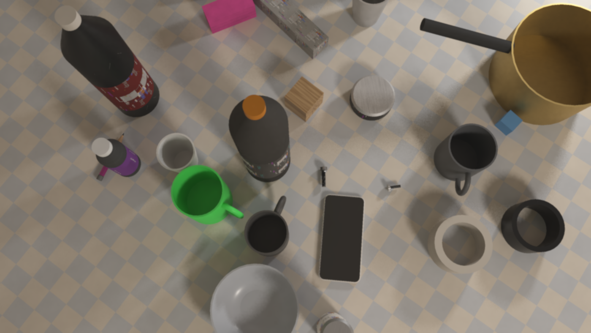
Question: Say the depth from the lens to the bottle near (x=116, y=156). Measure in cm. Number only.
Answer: 84

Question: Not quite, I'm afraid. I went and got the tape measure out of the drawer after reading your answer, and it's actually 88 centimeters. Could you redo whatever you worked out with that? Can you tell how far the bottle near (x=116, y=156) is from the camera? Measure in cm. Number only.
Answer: 88

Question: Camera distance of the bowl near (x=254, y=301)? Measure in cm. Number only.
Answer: 92.7

